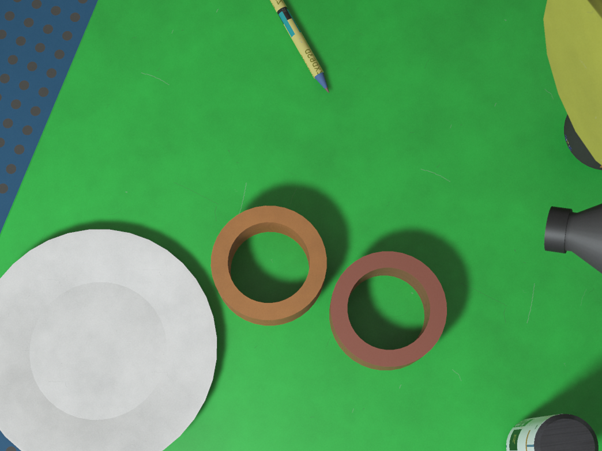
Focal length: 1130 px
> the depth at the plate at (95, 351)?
The distance from the camera to the plate at (95, 351) is 107.5 cm.
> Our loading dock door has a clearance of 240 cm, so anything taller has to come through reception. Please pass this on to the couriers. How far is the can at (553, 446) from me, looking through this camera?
Relative to the camera, the can at (553, 446) sits at a depth of 93.3 cm.
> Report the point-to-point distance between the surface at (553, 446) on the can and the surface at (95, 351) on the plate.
A string stretched from the surface at (553, 446) on the can to the surface at (95, 351) on the plate would measure 43.1 cm.
